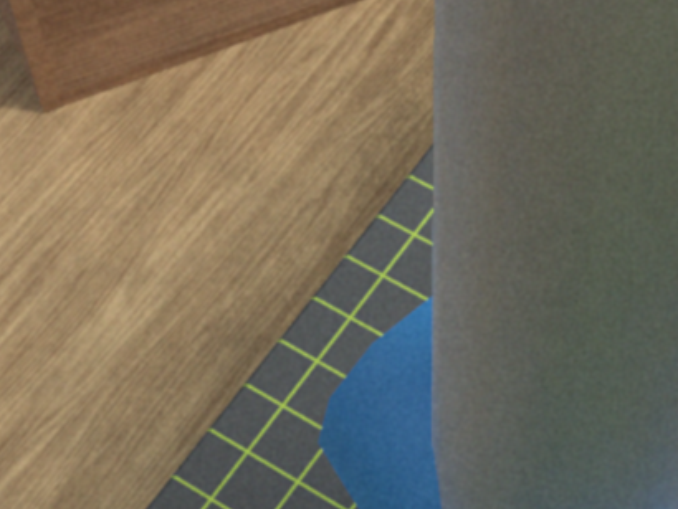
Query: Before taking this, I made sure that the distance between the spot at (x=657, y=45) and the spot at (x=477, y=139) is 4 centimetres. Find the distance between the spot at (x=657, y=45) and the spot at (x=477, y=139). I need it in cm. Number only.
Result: 4
